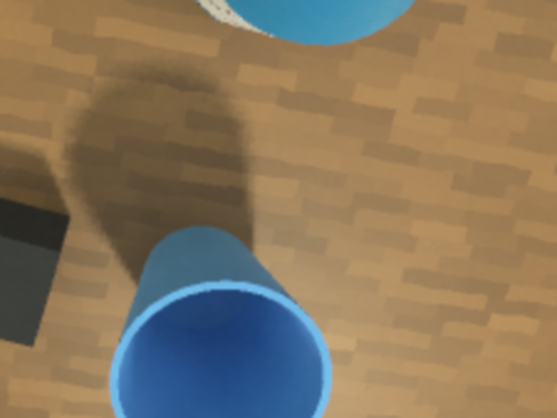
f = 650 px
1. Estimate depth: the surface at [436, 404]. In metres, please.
roughly 0.378 m
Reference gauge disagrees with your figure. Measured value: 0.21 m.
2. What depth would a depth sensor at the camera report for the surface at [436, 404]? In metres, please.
0.21 m
